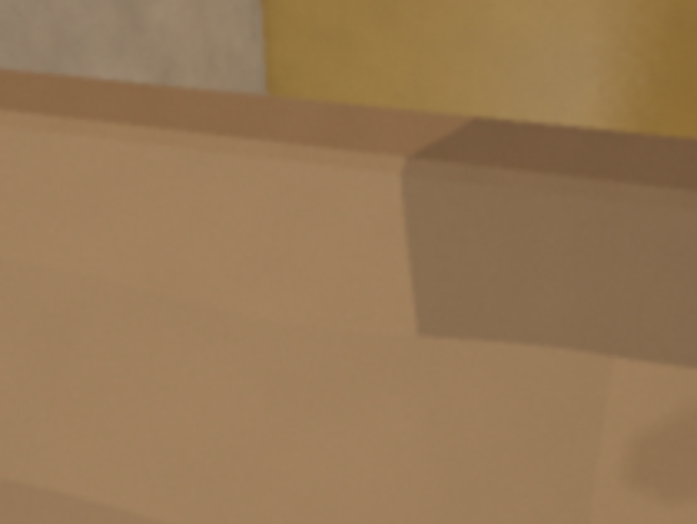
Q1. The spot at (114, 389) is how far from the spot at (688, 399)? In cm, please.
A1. 10 cm.

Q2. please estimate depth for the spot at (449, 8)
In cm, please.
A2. 86 cm.

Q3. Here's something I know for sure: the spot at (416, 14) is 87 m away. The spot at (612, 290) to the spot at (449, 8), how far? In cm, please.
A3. 76.9 cm.

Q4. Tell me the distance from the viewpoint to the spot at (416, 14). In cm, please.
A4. I think there's been a mix-up: it looks like 87.4 cm, not 87 m.

